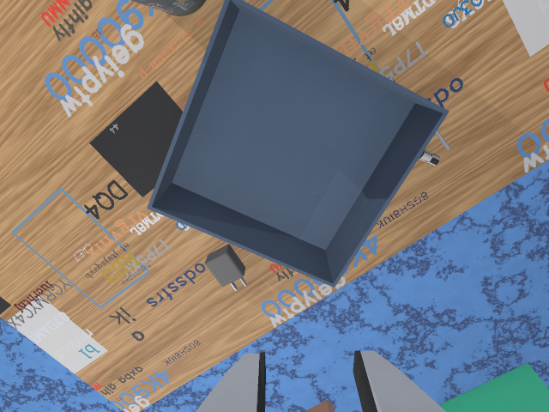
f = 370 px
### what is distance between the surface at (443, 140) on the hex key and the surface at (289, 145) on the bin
About 0.151 meters.

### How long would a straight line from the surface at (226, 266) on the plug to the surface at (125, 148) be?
About 0.16 meters.

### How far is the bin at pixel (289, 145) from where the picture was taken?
About 0.363 meters.

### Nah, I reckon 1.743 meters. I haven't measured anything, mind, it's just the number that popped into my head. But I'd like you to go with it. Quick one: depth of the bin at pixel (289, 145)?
About 0.363 meters.

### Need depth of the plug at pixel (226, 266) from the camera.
About 0.397 meters.

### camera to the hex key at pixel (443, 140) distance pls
About 0.359 meters.

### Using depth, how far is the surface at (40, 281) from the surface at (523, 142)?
About 0.549 meters.

